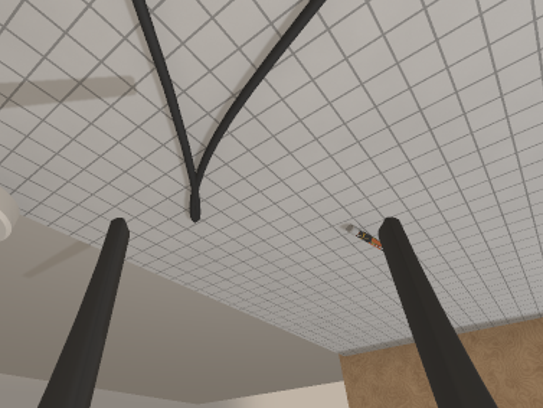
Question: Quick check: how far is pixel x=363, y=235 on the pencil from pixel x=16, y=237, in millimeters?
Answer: about 1740 millimeters

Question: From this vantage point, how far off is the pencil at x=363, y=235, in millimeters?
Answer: about 342 millimeters

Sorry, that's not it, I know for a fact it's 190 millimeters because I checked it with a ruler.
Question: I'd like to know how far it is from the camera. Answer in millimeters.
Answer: 190 millimeters

